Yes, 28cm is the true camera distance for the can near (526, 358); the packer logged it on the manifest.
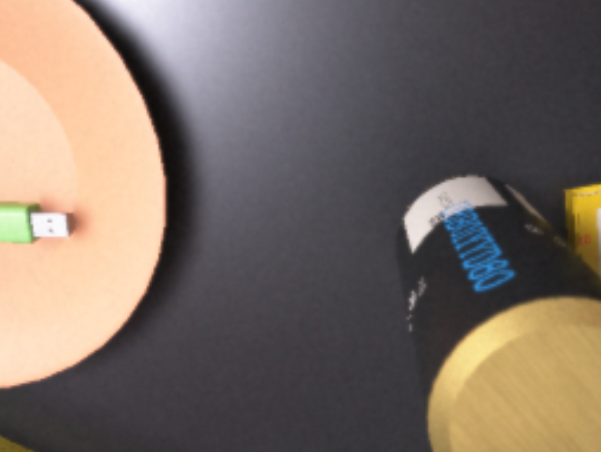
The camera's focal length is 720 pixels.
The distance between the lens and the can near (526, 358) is 28cm.
